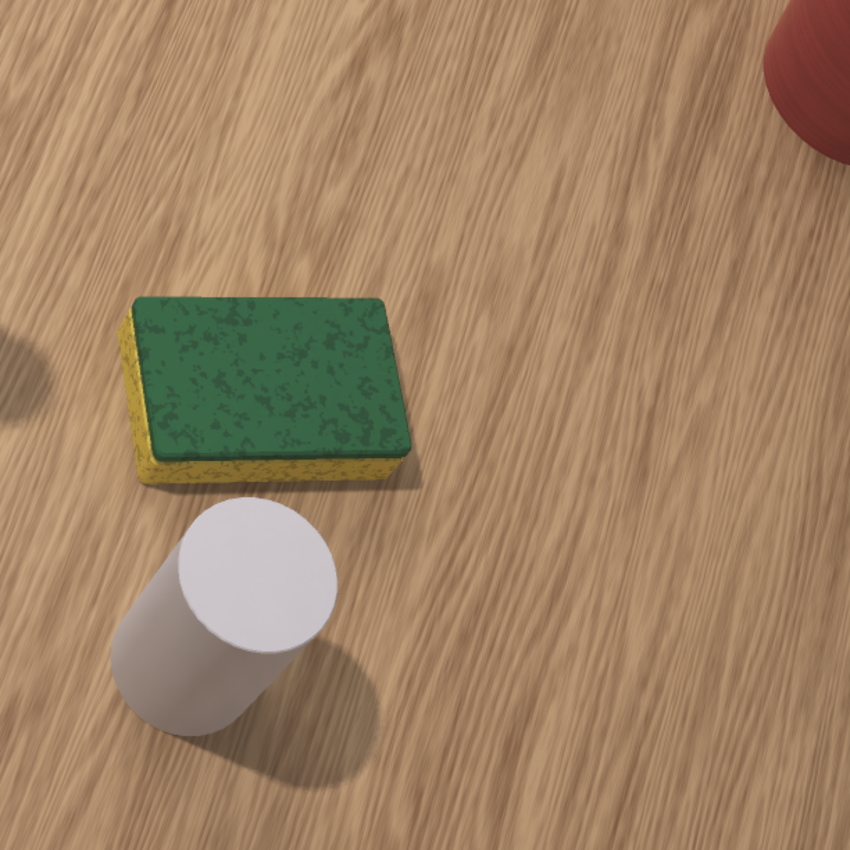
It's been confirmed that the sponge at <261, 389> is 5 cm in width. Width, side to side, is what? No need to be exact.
5 cm
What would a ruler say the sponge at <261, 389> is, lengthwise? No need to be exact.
7 cm
